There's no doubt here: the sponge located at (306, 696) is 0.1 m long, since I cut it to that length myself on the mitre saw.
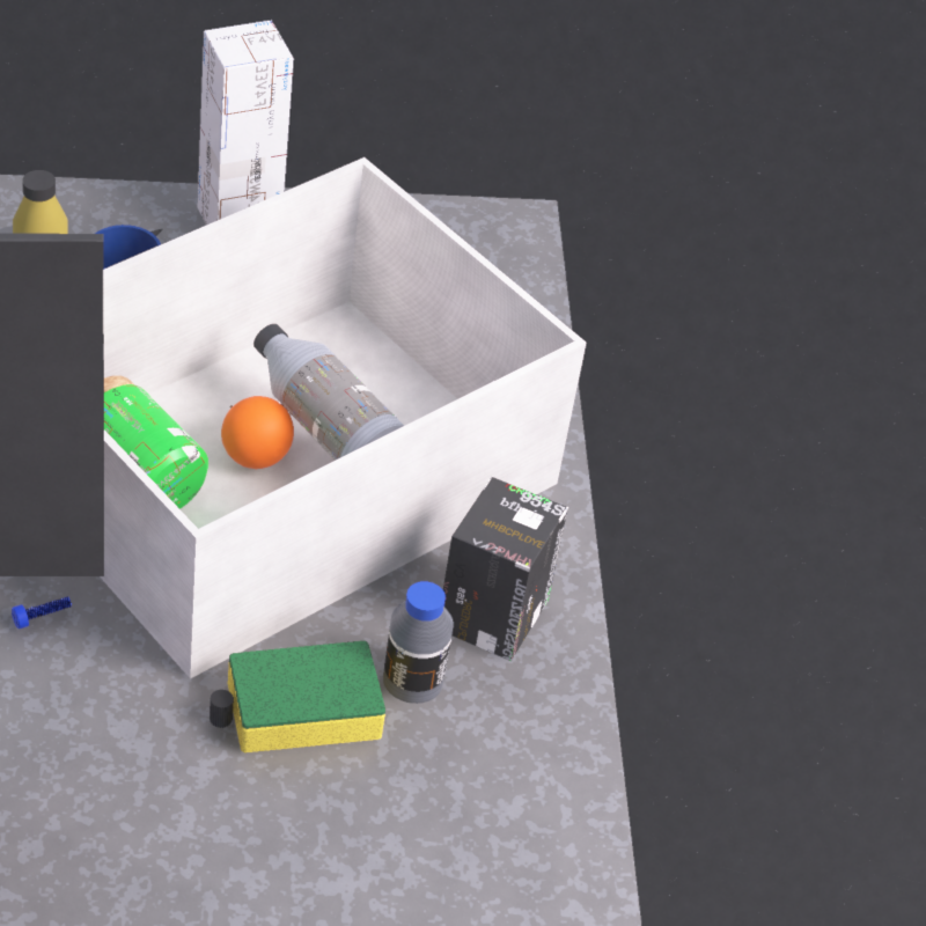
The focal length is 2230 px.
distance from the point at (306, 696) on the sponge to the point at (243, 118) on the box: 0.5 m
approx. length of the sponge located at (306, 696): 0.1 m
